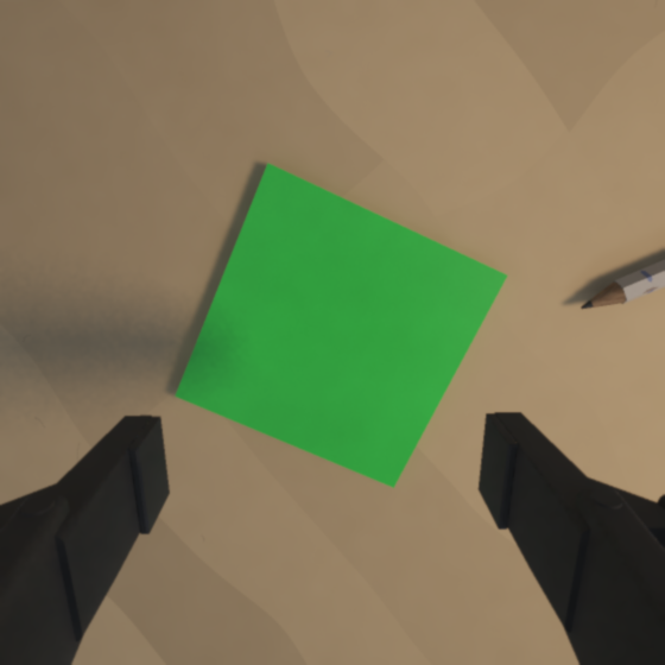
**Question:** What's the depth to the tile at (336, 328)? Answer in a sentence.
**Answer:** That's 188 mm.

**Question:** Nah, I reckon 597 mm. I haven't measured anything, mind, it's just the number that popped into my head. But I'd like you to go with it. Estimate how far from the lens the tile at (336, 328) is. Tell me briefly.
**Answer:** About 188 mm.

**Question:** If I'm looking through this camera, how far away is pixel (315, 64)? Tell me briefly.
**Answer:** Approximately 171 mm.

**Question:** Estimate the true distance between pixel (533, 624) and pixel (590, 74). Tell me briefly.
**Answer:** Roughly 234 mm.

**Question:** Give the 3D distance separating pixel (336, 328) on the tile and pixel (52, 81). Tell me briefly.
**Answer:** Roughly 137 mm in a straight line.

